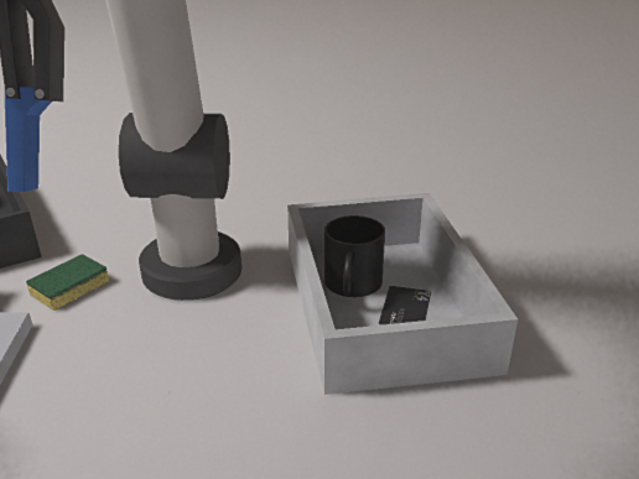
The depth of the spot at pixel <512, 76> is 167.1 cm.
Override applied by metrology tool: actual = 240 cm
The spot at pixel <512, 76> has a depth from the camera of 240 cm.
